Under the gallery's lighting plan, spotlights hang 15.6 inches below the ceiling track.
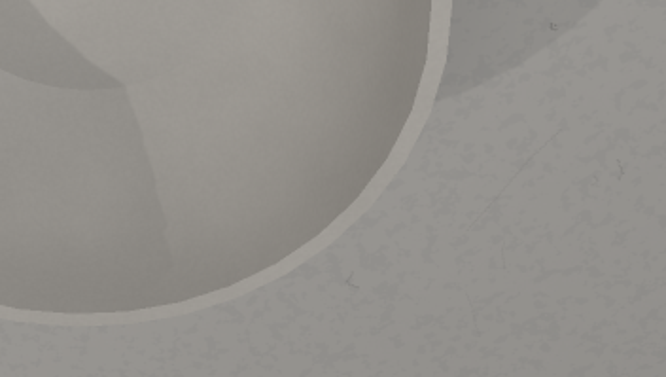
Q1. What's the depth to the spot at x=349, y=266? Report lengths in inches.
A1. ~10.5 inches.

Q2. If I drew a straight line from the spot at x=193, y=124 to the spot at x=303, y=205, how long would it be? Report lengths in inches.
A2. ~1.1 inches.

